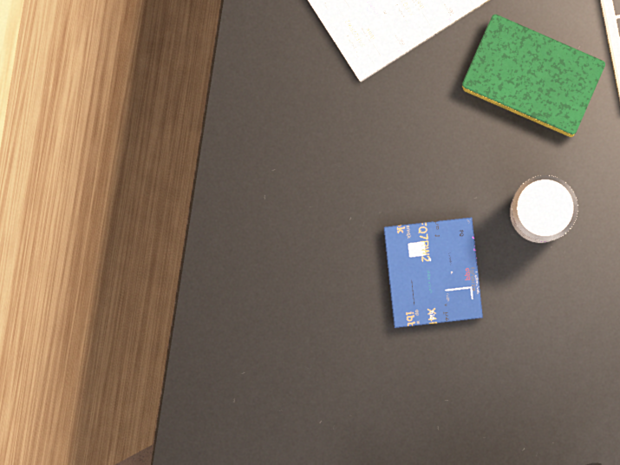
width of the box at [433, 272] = 7 cm
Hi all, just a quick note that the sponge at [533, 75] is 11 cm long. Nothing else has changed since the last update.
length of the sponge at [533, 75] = 11 cm
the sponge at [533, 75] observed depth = 179 cm
